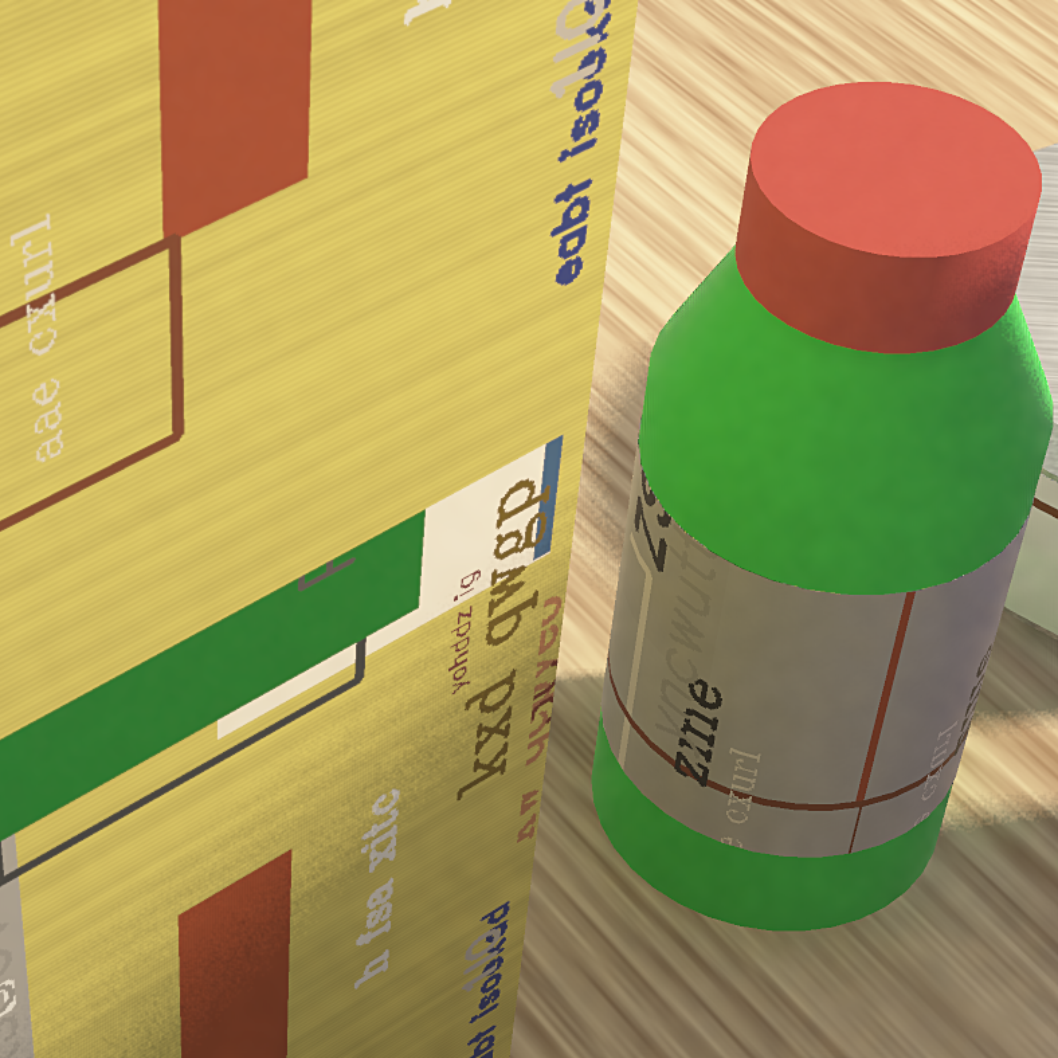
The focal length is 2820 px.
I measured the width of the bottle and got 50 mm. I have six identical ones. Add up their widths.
300 mm

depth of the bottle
348 mm

